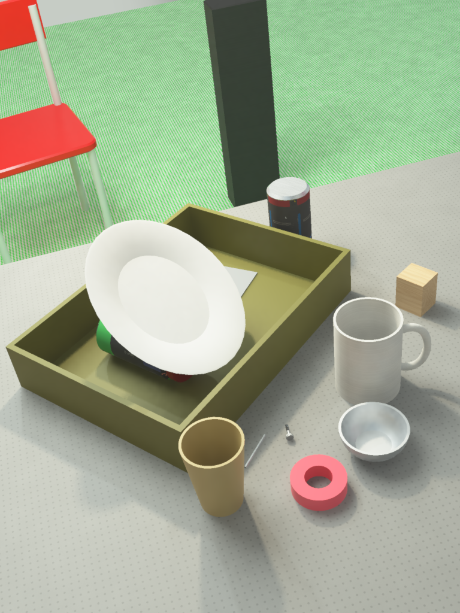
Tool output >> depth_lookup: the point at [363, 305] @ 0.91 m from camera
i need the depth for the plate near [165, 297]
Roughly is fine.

0.96 m

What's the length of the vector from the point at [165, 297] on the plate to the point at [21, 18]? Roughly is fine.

1.89 m

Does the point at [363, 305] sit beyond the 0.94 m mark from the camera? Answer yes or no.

No

